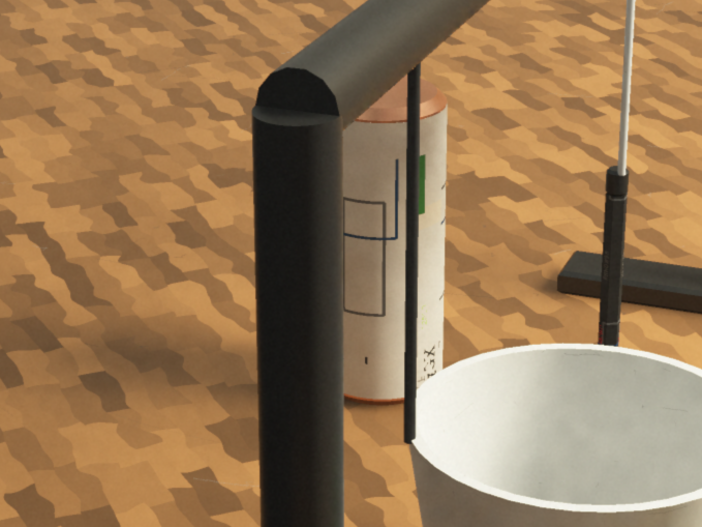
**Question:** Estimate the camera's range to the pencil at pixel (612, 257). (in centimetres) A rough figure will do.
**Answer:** 70 centimetres

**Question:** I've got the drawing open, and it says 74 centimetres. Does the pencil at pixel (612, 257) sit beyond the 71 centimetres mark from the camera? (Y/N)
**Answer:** Y

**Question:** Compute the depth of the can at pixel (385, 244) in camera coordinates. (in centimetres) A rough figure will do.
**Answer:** 88 centimetres

